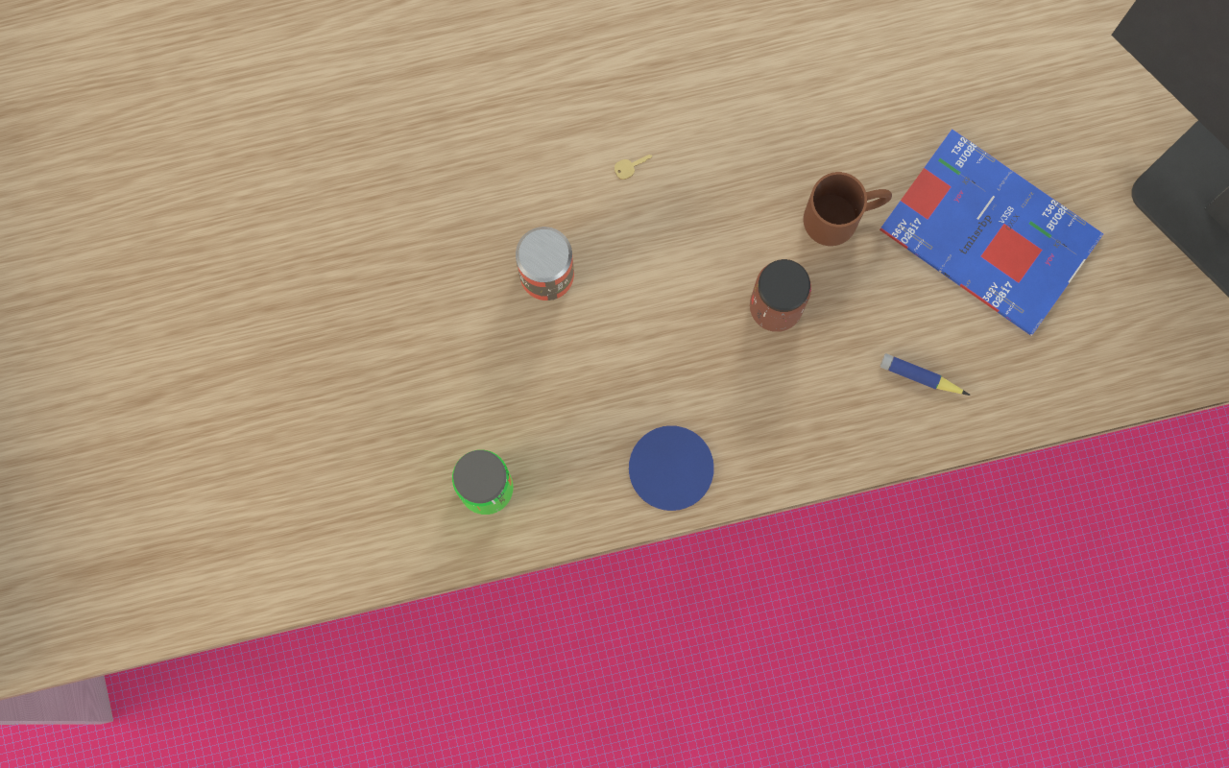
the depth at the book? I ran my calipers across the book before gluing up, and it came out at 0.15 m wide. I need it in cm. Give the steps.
True size ≈ 15.0 cm (given)
Edge pixels: (956, 282), (1027, 180)
Apparent size = sqrt((1027 - 956)^2 + (282 - 180)^2) = 124 px
Focal length ≈ 2230 px
Distance = focal length * true size / apparent size = 2230 * 15.0 / 124 = 269.8 cm
